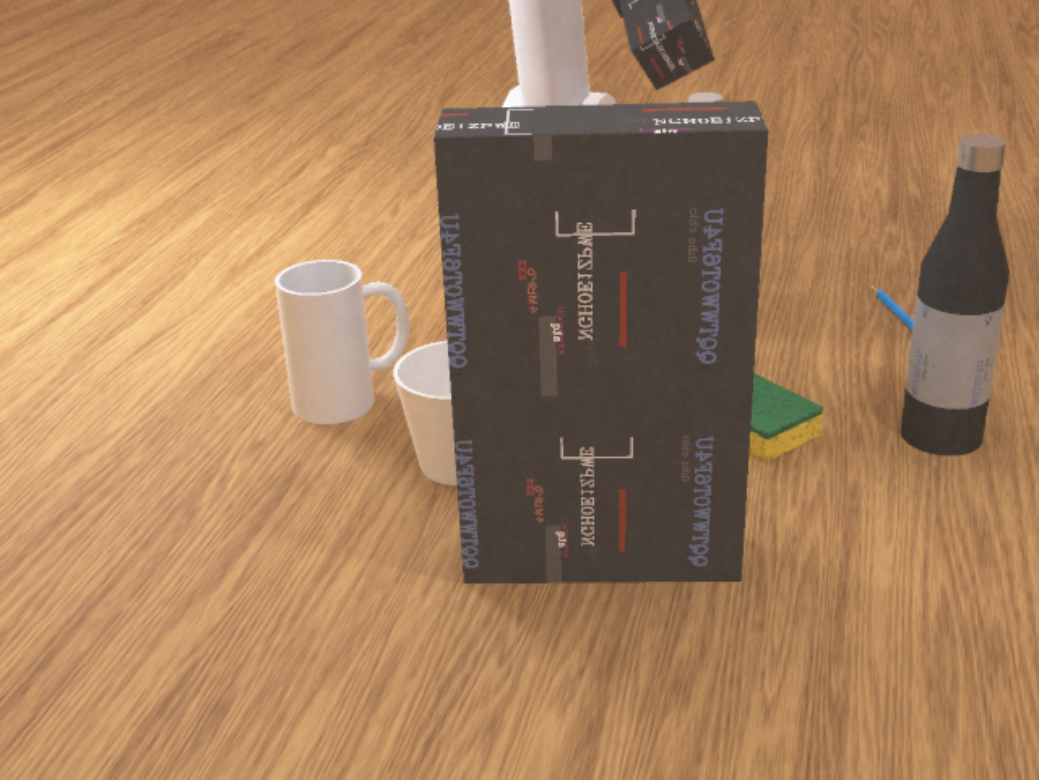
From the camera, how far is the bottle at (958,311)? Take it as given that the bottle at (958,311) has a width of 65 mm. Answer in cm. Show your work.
True size: about 6.5 cm (from the question)
Edges: (917, 288), (1004, 300)
Size in the image = sqrt((1004 - 917)^2 + (300 - 288)^2) = 88 px
Focal length: about 1310 px
Depth = focal length * true size / size in the image = 1310 * 6.5 / 88 = 96.8 cm
